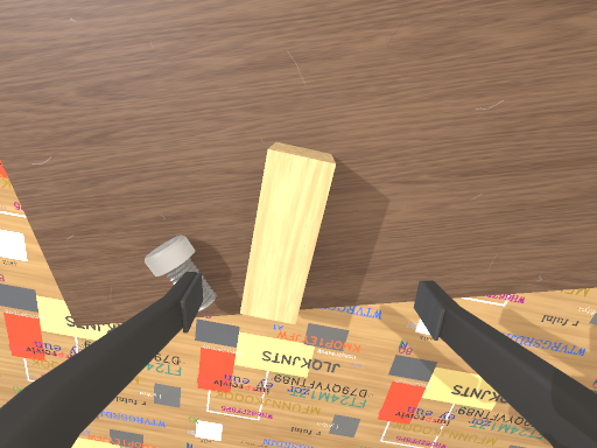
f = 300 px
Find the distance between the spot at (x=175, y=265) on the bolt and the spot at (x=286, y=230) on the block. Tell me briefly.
Around 81 millimetres, point to point.
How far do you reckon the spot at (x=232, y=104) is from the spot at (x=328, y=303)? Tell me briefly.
Approximately 160 millimetres.
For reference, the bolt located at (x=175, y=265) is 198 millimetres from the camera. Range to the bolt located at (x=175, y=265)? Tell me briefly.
Depth: 198 millimetres.
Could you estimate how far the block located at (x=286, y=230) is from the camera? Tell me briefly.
The camera is 174 millimetres from the block located at (x=286, y=230).
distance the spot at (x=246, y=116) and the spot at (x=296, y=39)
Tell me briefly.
Straight line: 53 millimetres.
